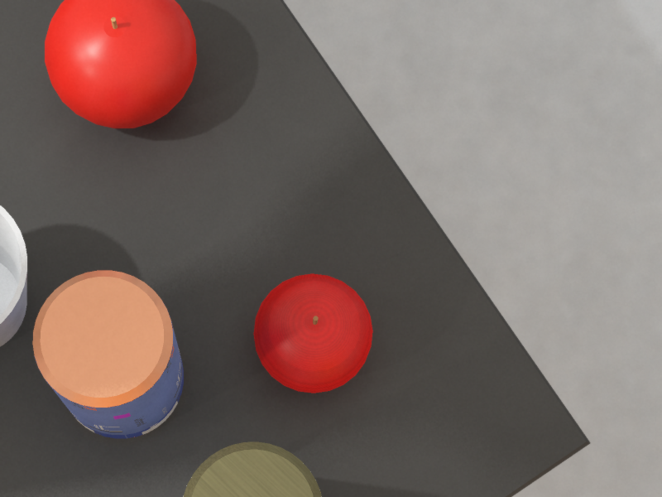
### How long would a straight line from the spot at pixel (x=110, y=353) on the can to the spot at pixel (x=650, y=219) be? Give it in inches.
38.7in.

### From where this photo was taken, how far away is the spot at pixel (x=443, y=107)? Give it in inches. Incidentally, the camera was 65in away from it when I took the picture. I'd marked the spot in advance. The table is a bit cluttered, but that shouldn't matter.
65in.

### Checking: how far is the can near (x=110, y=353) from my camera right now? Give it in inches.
29.6in.

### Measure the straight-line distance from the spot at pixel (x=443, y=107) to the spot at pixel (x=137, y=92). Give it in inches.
32.9in.

